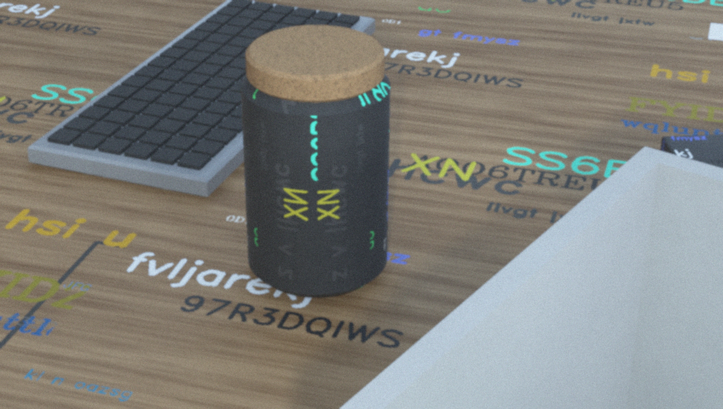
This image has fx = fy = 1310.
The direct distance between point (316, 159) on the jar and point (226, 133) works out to 20.2 cm.
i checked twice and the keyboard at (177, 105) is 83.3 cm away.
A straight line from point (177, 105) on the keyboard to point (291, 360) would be 26.8 cm long.
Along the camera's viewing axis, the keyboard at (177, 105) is 83.3 cm out.
